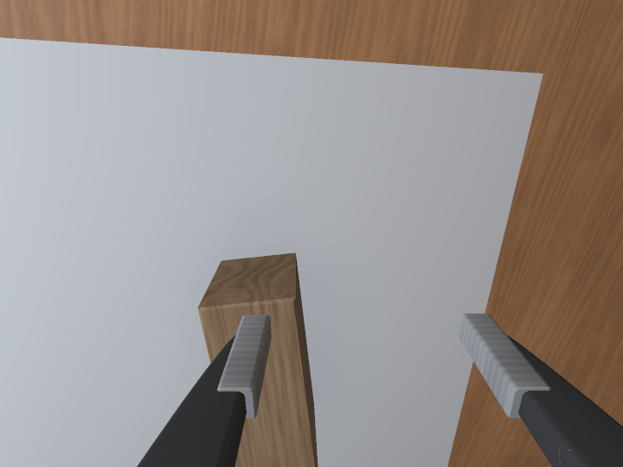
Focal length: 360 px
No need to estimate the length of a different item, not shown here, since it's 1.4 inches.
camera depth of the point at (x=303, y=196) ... 6 inches.
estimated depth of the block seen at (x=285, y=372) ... 5 inches.
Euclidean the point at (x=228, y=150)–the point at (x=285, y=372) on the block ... 4 inches.
